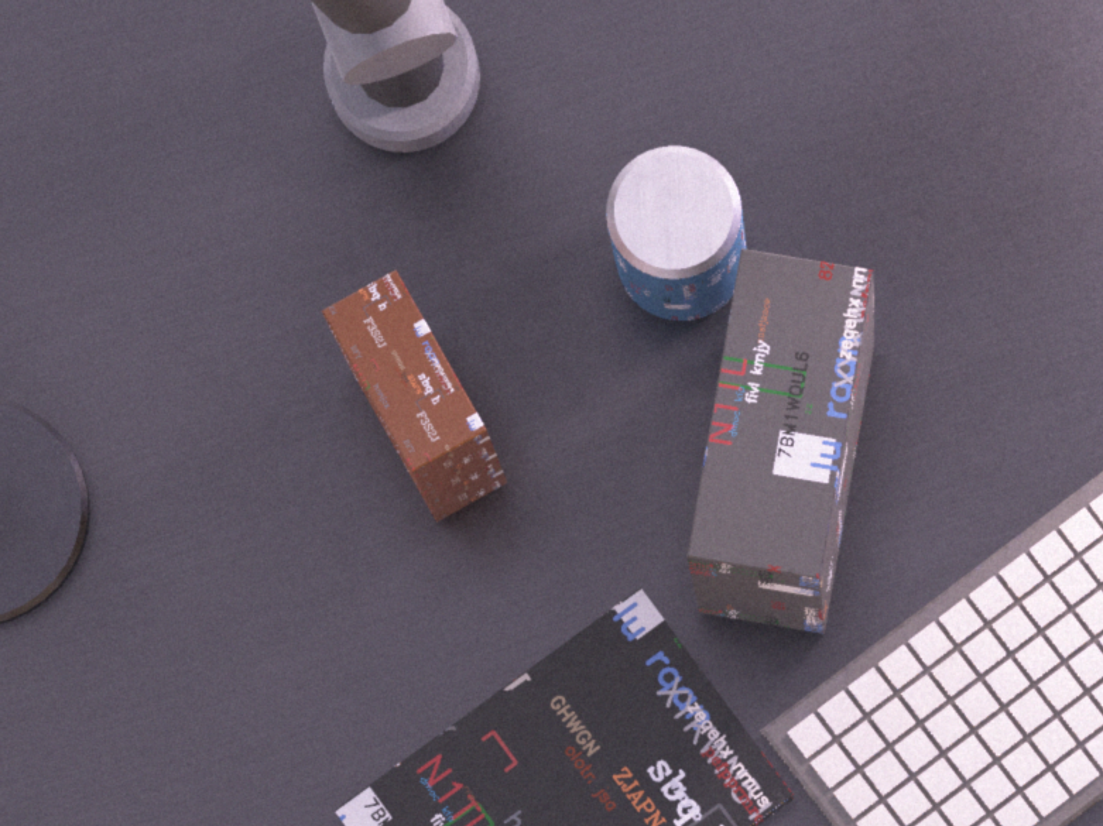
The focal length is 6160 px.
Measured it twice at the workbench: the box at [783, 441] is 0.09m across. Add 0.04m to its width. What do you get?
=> 0.13m
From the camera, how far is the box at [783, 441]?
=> approx. 3.62m
